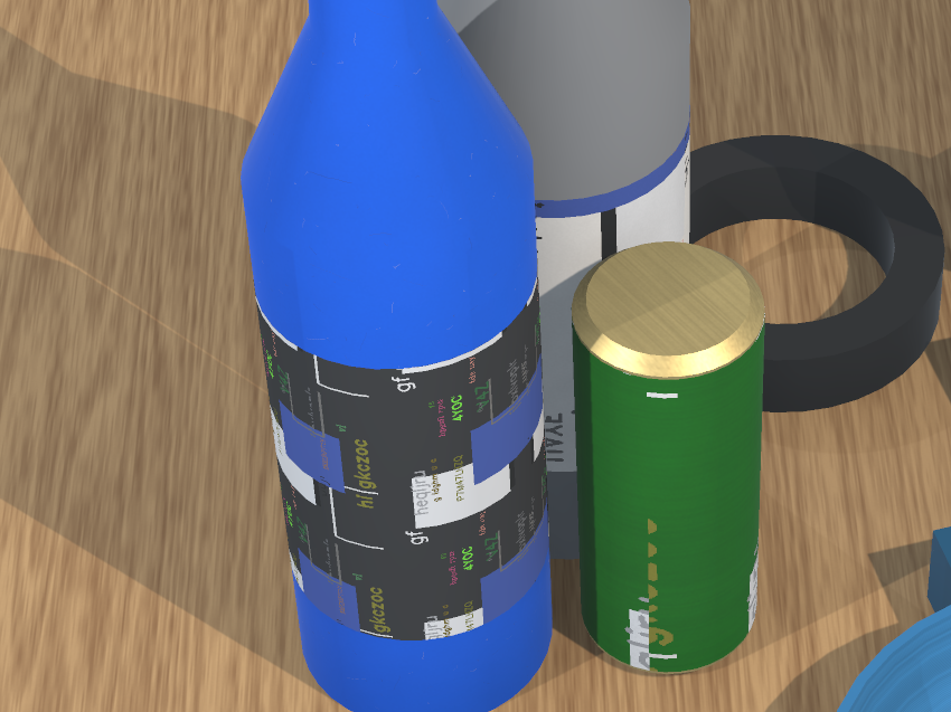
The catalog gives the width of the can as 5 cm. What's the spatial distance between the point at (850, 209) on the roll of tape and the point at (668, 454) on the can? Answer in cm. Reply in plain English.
Going straight from the point at (850, 209) on the roll of tape to the point at (668, 454) on the can covers 21 cm.

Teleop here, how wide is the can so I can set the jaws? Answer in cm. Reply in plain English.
The physical width of the can comes out to 5 cm.

